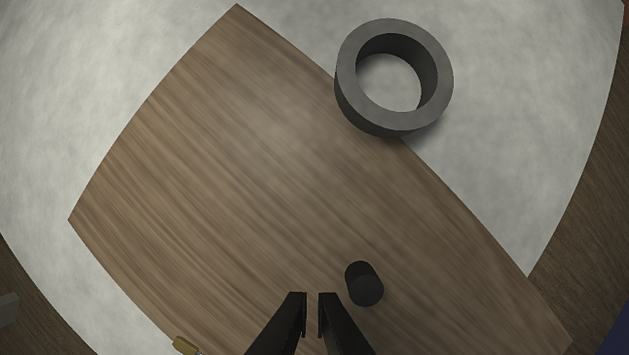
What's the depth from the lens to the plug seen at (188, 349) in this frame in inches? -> 11.3 inches.
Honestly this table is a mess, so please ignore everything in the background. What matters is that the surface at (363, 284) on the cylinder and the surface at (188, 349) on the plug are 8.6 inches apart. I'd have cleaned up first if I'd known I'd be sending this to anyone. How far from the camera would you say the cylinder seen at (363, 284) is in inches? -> 9.7 inches.
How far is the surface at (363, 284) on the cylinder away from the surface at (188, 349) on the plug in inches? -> 8.6 inches.
